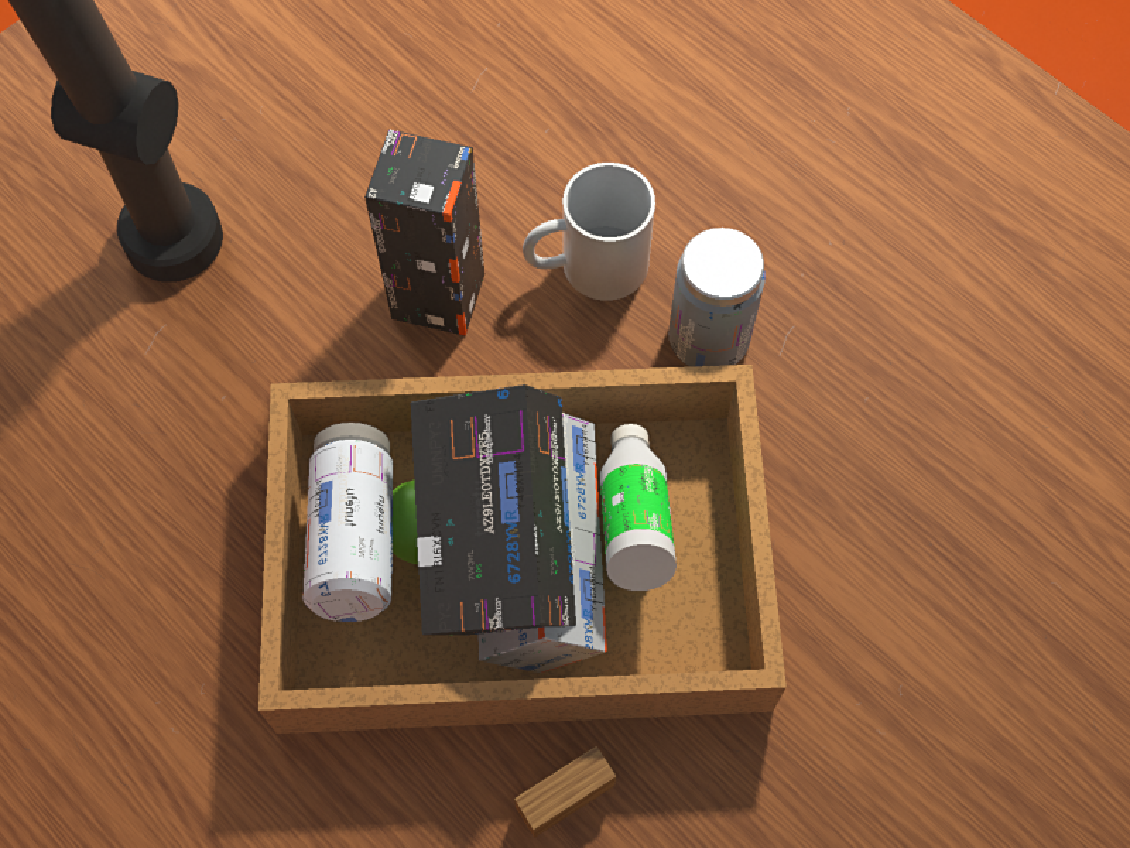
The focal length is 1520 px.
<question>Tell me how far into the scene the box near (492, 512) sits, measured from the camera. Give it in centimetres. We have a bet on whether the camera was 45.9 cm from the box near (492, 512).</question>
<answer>I'd say 108.2 cm.</answer>
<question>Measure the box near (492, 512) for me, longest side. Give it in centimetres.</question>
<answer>I make the box near (492, 512) about 17.3 cm.</answer>
